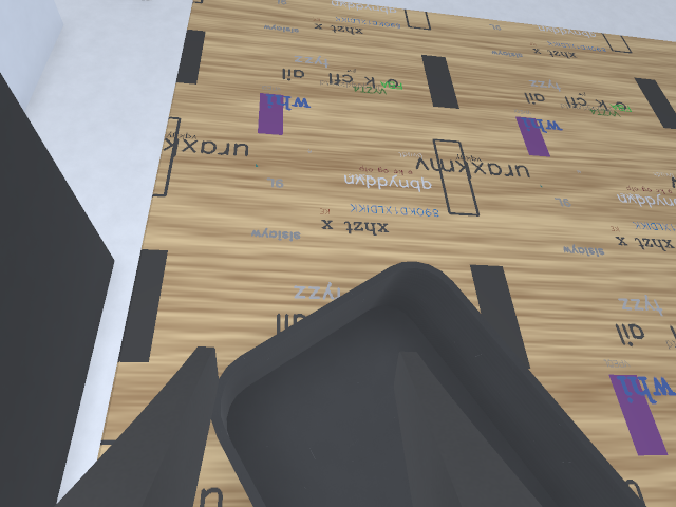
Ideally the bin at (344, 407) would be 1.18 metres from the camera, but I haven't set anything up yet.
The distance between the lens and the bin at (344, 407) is 0.29 metres.
